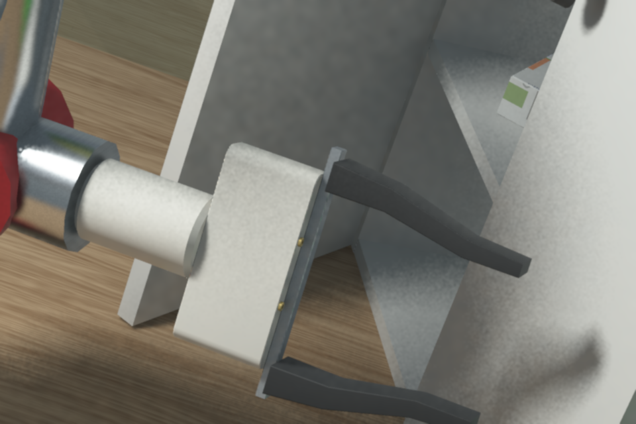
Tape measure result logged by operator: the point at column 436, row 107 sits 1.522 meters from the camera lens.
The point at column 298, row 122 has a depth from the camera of 1.411 meters.
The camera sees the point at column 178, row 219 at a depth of 1.077 meters.
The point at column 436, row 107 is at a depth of 1.522 meters.
